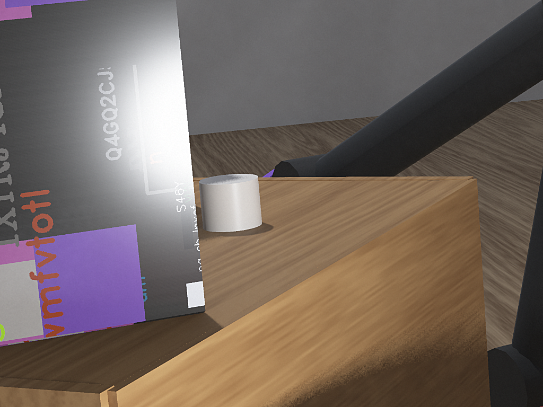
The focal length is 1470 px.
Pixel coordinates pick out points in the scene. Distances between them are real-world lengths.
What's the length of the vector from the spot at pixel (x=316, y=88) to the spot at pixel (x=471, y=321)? 2789 millimeters
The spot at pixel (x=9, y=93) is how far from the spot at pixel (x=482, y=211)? 1848 millimeters
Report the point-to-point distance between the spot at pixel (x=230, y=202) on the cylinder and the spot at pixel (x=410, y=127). 394 millimeters
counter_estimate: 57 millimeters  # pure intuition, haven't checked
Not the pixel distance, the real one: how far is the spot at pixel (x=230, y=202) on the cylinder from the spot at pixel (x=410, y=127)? 394 millimeters
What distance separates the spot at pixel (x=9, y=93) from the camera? 524 millimeters
